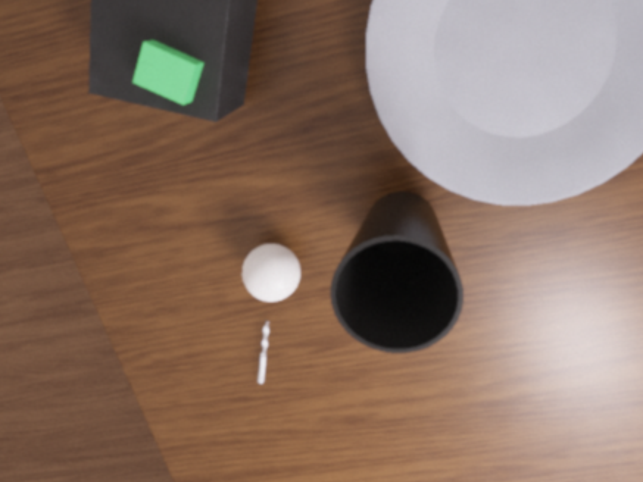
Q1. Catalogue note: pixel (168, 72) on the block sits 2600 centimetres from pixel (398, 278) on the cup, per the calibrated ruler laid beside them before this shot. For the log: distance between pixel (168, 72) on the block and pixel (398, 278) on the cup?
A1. I think there's been a mix-up: it looks like 20.1 centimetres, not 2600 centimetres.

